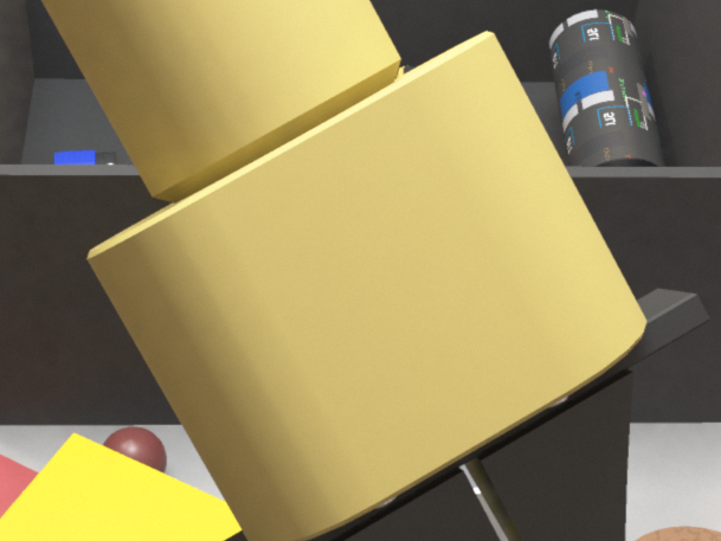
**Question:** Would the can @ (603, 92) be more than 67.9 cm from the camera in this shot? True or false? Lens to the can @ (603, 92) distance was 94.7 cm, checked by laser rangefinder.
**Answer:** True

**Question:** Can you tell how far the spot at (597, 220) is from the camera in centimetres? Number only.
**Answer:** 76.8

